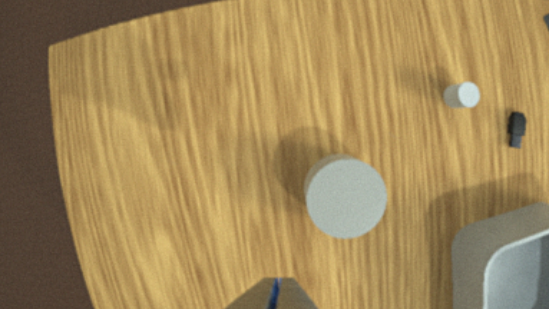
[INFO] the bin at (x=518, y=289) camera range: 0.267 meters.
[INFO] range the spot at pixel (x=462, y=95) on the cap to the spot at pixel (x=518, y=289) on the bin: 0.217 meters.
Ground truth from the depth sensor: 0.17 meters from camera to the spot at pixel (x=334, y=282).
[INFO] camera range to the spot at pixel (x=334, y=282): 0.17 meters.
